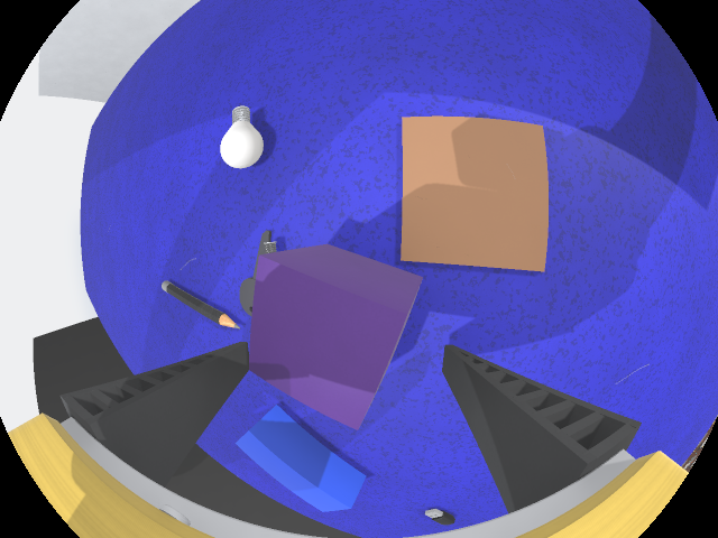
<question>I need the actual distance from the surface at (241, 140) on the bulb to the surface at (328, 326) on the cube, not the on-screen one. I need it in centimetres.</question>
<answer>11 centimeters</answer>
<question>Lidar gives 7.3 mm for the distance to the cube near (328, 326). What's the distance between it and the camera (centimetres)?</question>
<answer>That 7.3 mm doesn't fit this picture. I'd estimate 7.3 centimeters.</answer>
